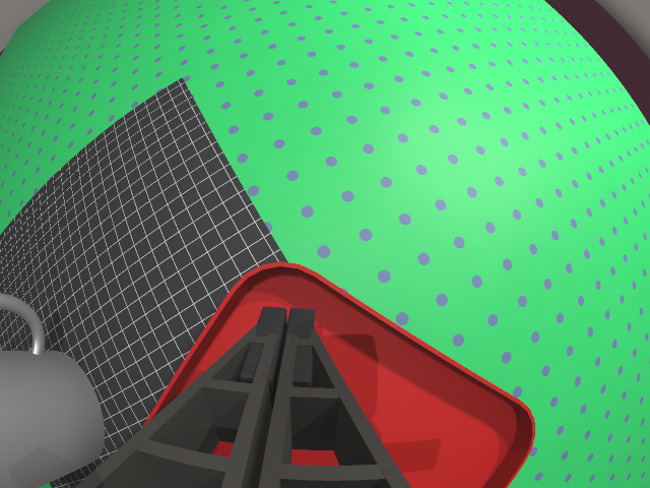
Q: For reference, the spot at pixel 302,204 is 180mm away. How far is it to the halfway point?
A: 90mm
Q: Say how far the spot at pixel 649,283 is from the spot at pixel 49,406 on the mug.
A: around 471mm
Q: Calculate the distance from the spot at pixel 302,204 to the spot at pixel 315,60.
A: around 130mm
